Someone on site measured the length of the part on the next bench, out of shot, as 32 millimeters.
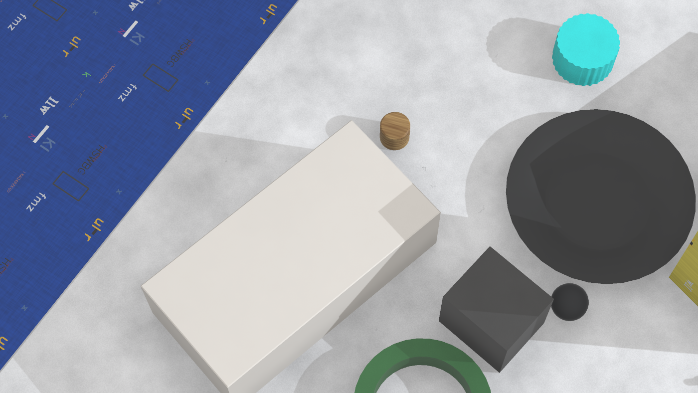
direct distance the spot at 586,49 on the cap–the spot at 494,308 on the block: 250 millimeters
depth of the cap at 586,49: 1140 millimeters
